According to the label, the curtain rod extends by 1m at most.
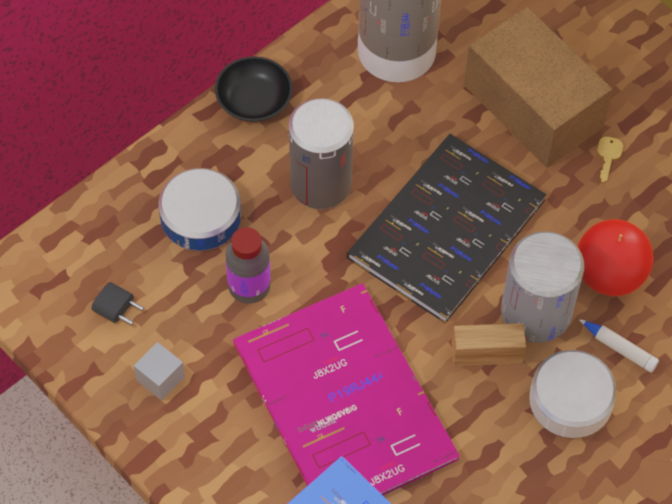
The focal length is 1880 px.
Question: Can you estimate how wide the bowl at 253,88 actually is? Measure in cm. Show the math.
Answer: Depth ≈ 205.3 cm
Edges: (215, 89), (292, 89)
Size in pixels = 292 − 215 = 77 px
Physical size = depth × size in pixels / focal length = 205.3 × 77 / 1880 = 8.4 cm
